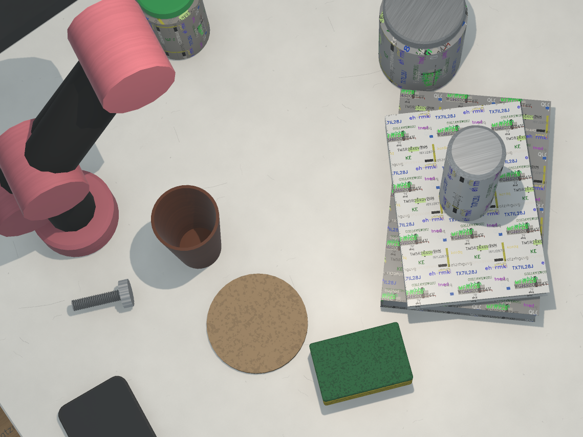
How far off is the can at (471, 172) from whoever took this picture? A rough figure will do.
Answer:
109 centimetres
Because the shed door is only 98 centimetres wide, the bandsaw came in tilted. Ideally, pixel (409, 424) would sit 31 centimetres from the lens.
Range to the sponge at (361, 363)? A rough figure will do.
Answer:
120 centimetres
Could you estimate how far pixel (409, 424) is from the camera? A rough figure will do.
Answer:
121 centimetres
